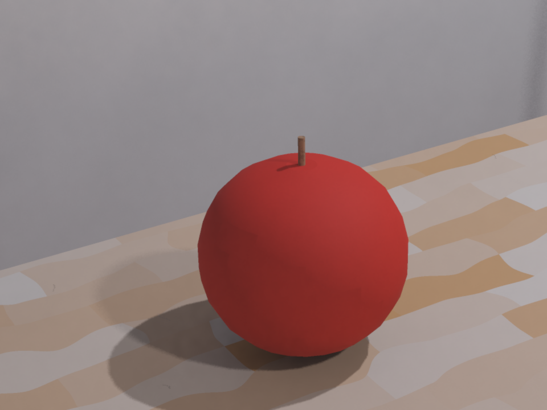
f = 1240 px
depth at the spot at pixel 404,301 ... 47.9 centimetres.
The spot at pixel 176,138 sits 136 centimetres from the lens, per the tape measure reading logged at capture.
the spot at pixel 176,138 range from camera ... 136 centimetres.
